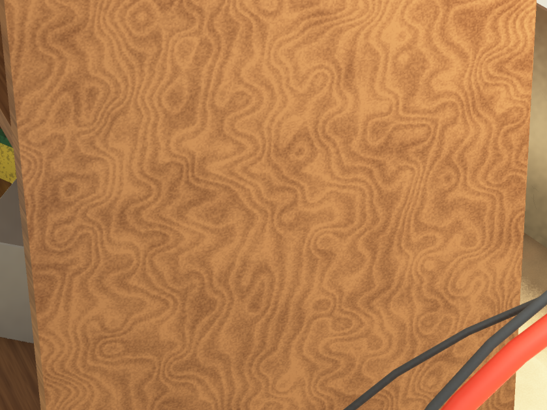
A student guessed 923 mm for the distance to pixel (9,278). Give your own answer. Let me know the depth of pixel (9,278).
1161 mm
